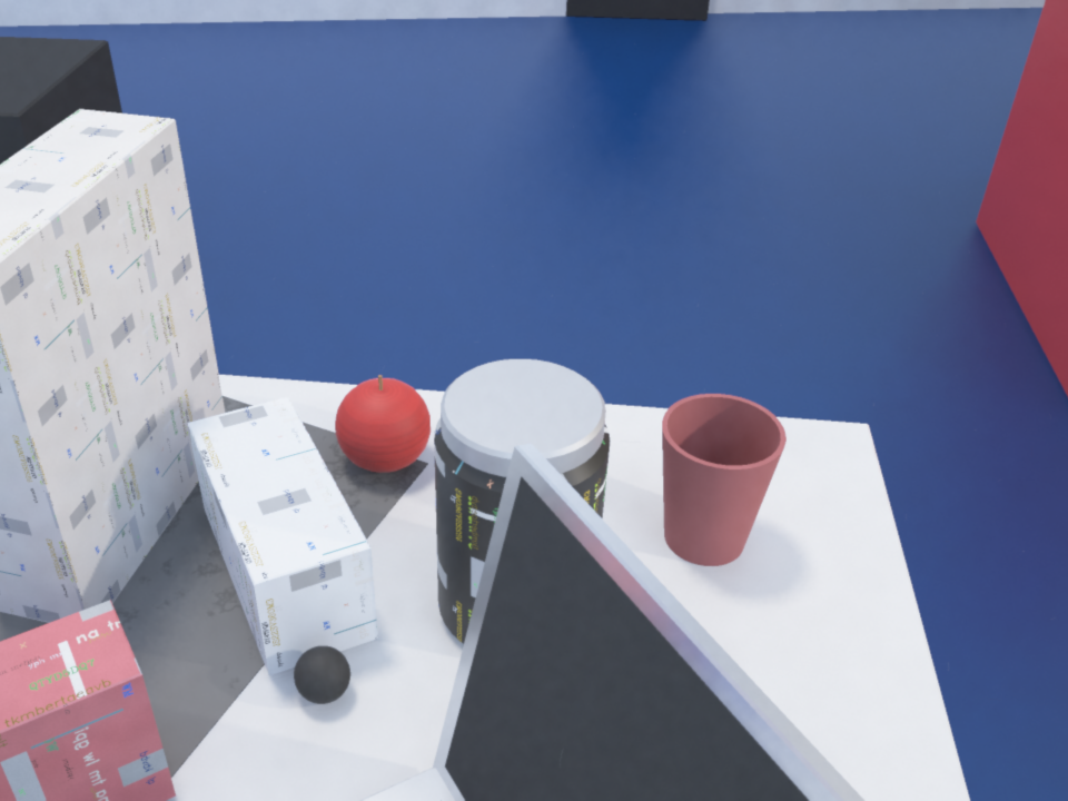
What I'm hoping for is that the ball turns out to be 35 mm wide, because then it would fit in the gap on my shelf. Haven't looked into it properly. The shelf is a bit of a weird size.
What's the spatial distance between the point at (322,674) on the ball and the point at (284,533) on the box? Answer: Close to 73 mm.
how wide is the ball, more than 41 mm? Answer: Nope
